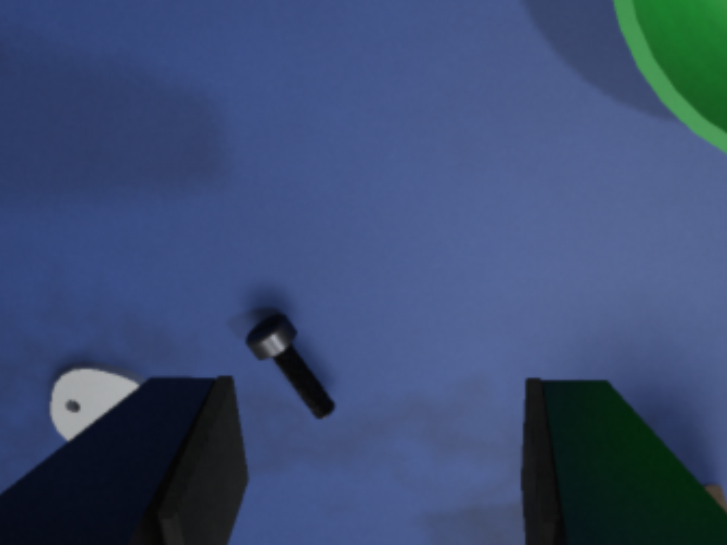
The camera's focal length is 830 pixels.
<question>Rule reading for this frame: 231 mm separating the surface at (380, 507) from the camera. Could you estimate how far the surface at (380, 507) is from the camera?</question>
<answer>231 mm</answer>
